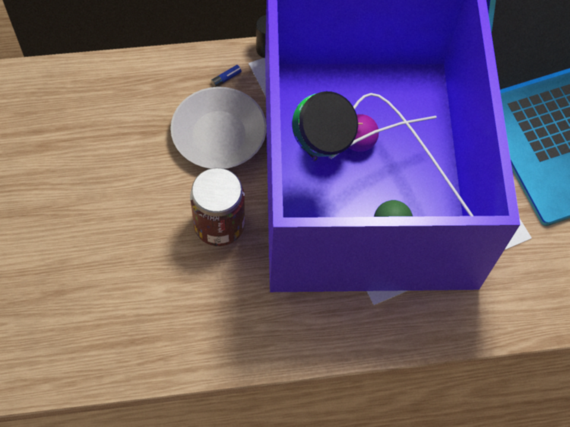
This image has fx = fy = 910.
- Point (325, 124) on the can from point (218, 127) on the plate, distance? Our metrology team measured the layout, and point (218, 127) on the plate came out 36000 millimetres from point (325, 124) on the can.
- That 36000 millimetres doesn't fit this picture. I'd estimate 257 millimetres.
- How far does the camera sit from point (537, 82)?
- I'd say 1447 millimetres.
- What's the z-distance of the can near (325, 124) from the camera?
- Maybe 1195 millimetres.
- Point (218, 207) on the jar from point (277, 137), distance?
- Approximately 142 millimetres.
